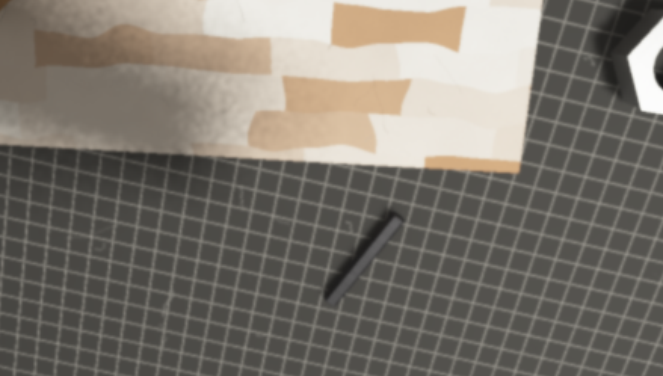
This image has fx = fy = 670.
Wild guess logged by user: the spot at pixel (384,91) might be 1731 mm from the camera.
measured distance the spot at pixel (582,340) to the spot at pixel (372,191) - 105 mm
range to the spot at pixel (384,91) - 239 mm
